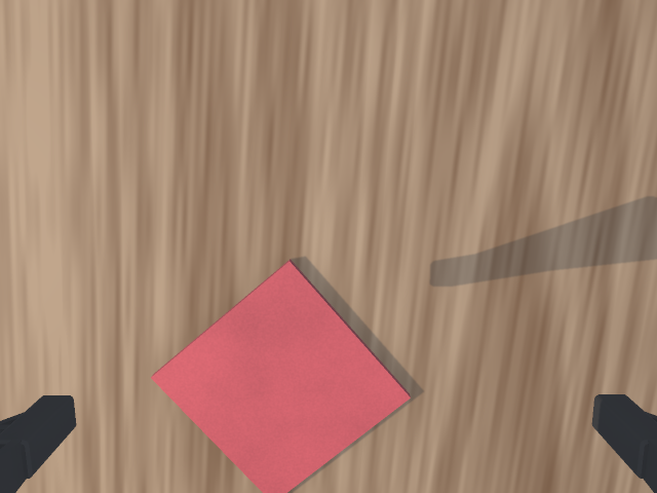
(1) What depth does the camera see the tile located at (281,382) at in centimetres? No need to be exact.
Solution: 17 centimeters.
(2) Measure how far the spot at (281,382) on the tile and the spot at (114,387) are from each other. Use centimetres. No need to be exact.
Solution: 5 centimeters.
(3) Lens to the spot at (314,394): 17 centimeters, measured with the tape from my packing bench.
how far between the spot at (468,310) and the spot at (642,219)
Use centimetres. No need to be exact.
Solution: 6 centimeters.
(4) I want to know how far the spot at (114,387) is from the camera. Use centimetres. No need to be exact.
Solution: 17 centimeters.
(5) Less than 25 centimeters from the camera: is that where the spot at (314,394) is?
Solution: Yes.
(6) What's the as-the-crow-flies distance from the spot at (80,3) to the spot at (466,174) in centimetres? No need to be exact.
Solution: 12 centimeters.
